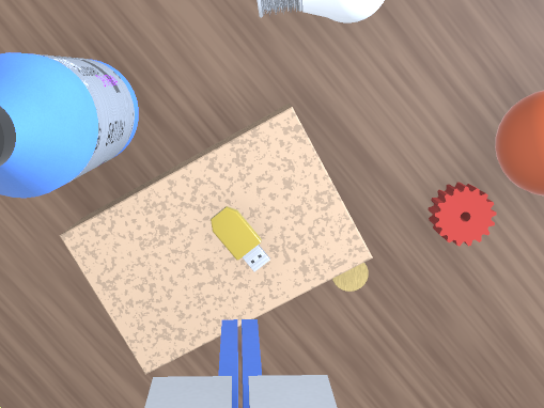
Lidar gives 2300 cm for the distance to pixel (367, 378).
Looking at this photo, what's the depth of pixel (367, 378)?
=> About 48.2 cm, going by the photo. Is 2300 cm a typo?
